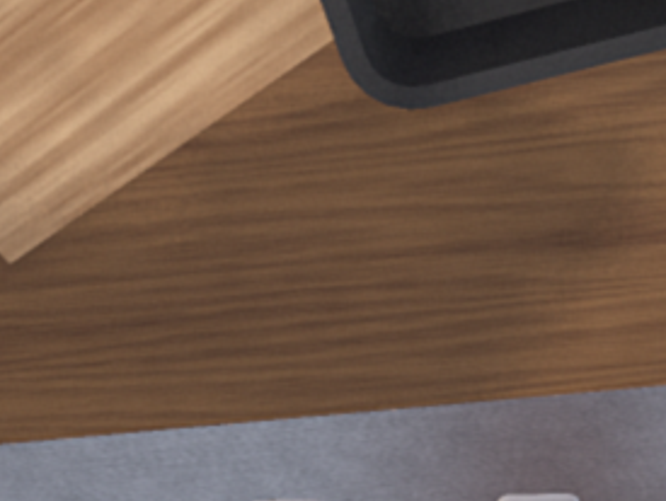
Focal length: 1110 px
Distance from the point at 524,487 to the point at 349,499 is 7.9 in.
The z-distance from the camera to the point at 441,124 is 11.3 in.
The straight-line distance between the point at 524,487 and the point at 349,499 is 7.9 in.
